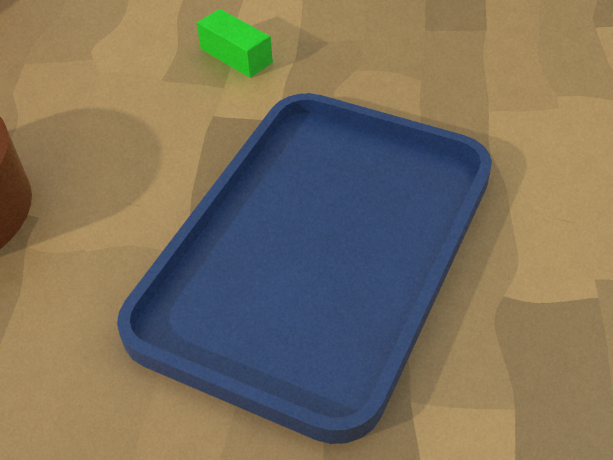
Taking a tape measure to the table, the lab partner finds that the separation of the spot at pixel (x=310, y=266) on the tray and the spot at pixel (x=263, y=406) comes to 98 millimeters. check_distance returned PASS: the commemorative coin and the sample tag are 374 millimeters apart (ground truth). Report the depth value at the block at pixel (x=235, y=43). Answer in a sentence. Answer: The block at pixel (x=235, y=43) has a depth from the camera of 570 millimeters.
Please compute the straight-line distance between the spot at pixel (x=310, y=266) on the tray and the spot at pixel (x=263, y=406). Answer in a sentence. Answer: Between the spot at pixel (x=310, y=266) on the tray and the spot at pixel (x=263, y=406), the distance is 98 millimeters.
